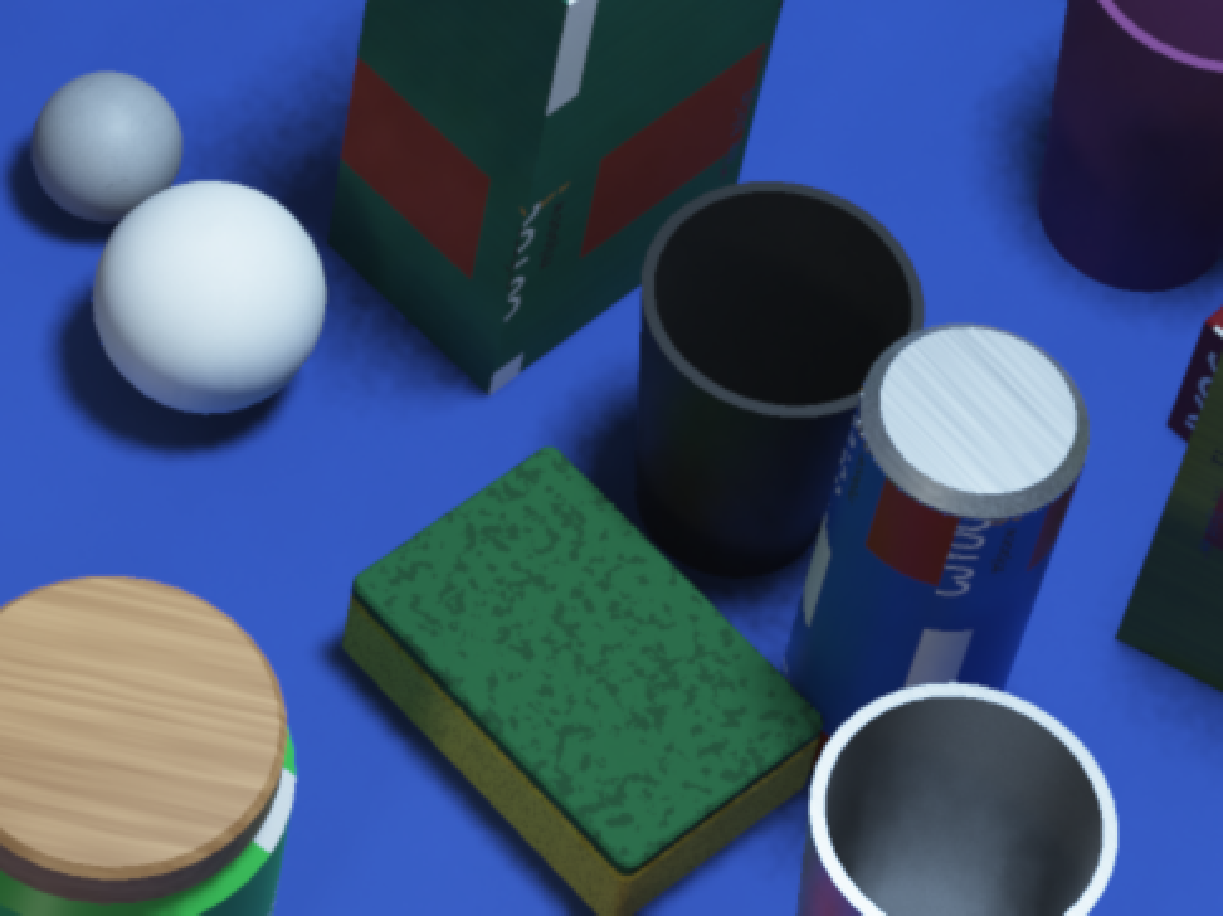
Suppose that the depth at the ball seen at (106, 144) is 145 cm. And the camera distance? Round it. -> 145 cm.
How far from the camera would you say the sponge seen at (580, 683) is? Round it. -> 138 cm.
